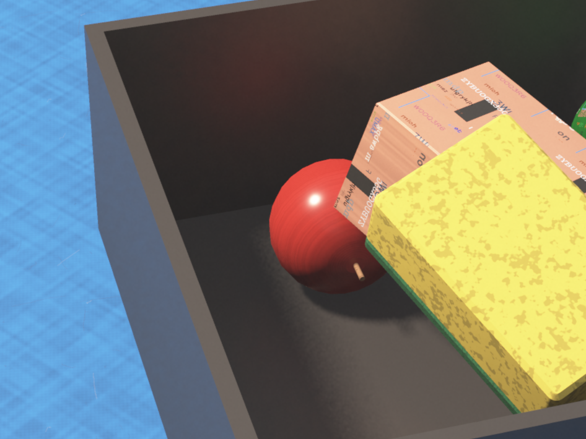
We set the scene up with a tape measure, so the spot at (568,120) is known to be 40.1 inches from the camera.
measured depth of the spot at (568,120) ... 40.1 inches.
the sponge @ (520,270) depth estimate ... 30 inches.
